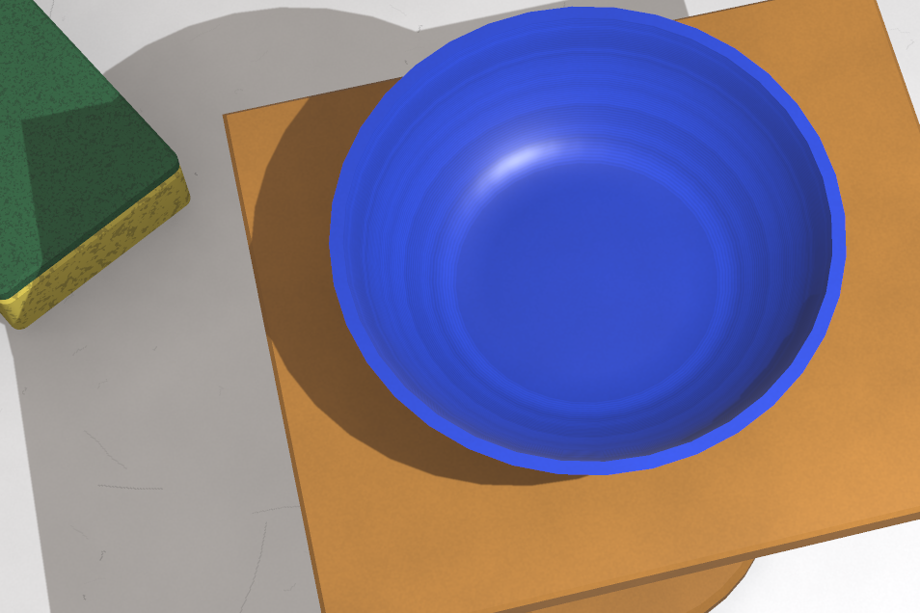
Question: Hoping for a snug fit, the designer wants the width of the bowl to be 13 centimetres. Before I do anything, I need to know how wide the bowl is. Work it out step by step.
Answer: Distance ≈ 49.9 cm
Opposite edges: (329, 240), (845, 240)
Size in pixels = 845 - 329 = 516 px
Focal length ≈ 2300 px
Real size = distance * size in pixels / focal length = 49.9 * 516 / 2300 = 11.2 cm
